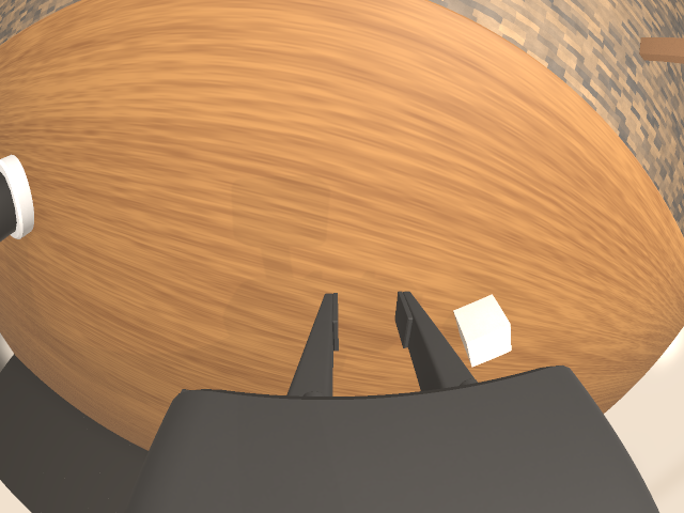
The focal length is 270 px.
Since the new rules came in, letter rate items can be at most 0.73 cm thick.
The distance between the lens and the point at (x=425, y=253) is 15 cm.
